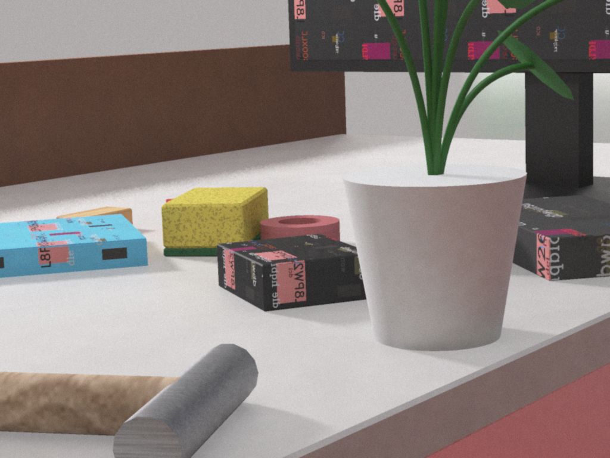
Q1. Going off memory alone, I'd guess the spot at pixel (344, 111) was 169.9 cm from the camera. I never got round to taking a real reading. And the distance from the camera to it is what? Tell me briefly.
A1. Somewhere near 189.9 cm.

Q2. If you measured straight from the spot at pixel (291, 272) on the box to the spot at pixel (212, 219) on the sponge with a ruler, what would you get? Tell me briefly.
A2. Roughly 18.9 cm.

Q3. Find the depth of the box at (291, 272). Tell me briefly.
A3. I'd say 78.9 cm.

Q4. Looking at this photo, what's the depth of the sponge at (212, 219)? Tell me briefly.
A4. Looks like 96.6 cm.

